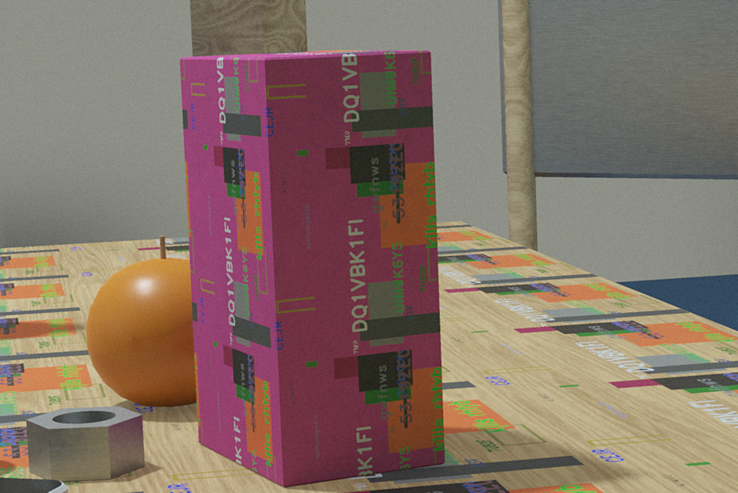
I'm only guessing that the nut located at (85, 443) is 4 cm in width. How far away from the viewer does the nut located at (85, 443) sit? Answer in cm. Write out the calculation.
Physical span ~ 4.4 cm
Endpoints: (27, 446), (143, 441)
Span in the image = sqrt((143 - 27)**2 + (446 - 441)**2) = 116 px
Focal length ~ 1950 px
Distance from the camera = focal length * physical span / span in the image = 1950 * 4.4 / 116 = 74.0 cm
